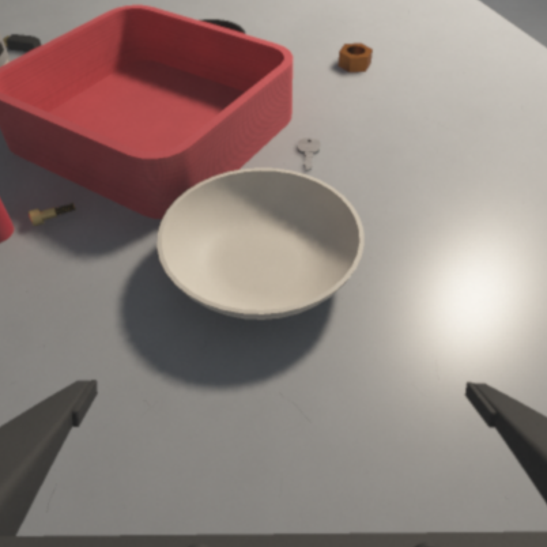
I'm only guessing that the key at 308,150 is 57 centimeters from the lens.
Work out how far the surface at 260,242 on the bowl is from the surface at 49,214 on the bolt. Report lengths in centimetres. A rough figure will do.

17

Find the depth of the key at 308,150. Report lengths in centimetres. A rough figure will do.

49

